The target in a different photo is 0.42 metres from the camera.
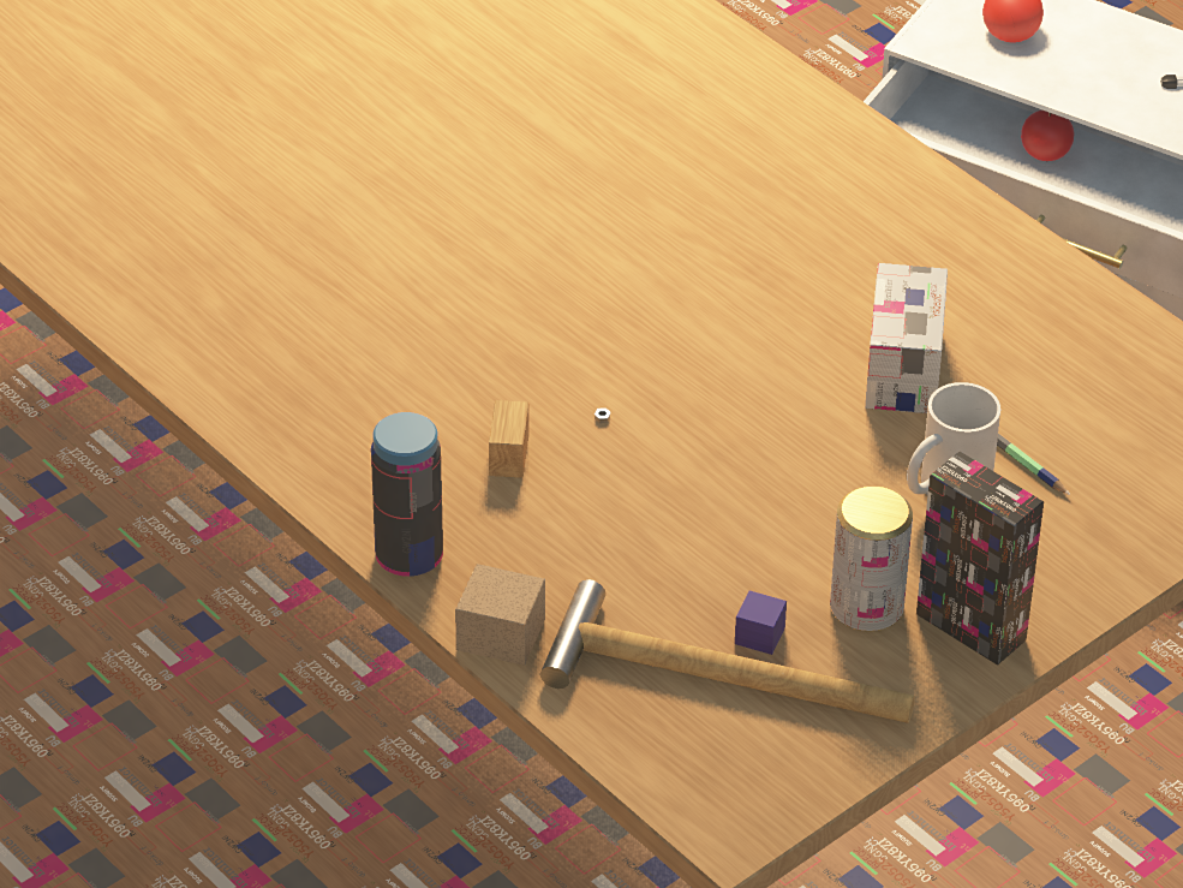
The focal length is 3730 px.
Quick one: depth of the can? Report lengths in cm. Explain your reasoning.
Physical size ≈ 13.2 cm
Edge pixels: (865, 630), (876, 486)
Size in the image = √((876 − 865)² + (630 − 486)²) = 144 px
Depth = focal length × physical size / size in the image = 3730 × 13.2 / 144 = 341.9 cm
